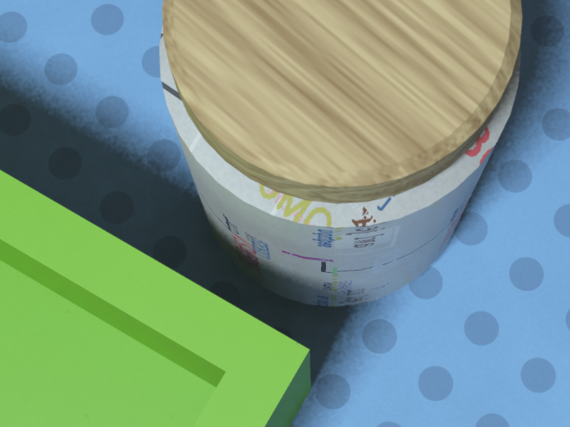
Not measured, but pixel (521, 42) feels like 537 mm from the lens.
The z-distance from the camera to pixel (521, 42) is 325 mm.
